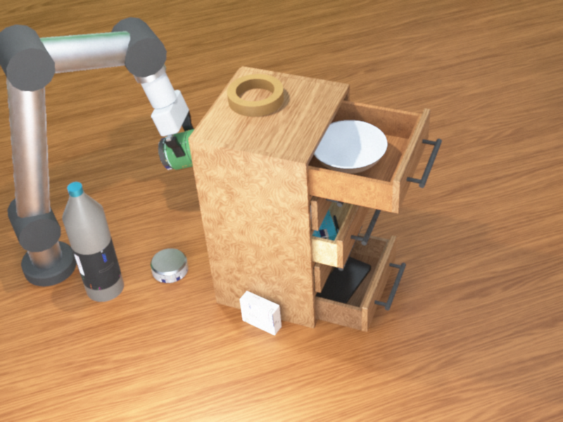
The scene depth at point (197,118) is 2.4 m.
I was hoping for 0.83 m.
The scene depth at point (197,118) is 2.4 m.
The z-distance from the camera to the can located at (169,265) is 1.93 m.
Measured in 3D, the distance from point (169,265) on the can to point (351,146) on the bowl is 0.54 m.
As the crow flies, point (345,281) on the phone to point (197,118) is 0.77 m.
